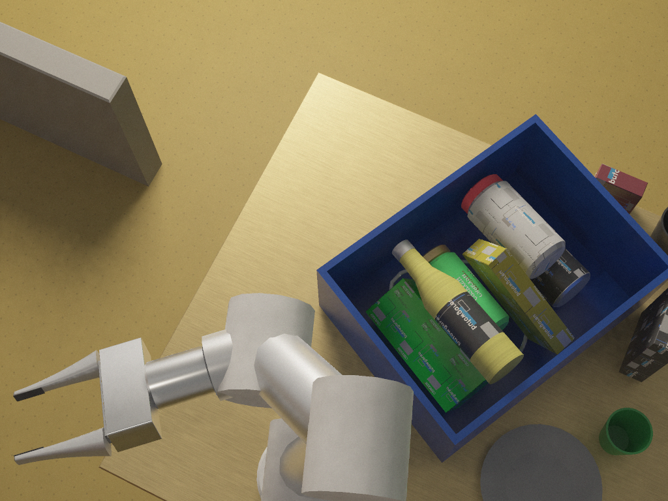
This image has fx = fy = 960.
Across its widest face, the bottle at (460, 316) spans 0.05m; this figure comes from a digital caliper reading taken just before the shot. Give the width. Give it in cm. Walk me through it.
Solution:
Actual size = 5.0 cm (given)
There's nothing to calculate: the width is 5.0 cm.
